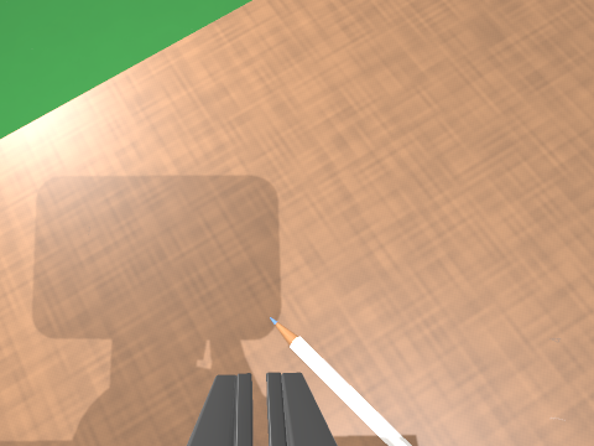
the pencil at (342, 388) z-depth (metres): 0.32
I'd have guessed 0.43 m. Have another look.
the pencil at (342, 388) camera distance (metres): 0.32
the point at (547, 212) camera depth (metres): 0.36
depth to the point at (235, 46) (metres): 0.41
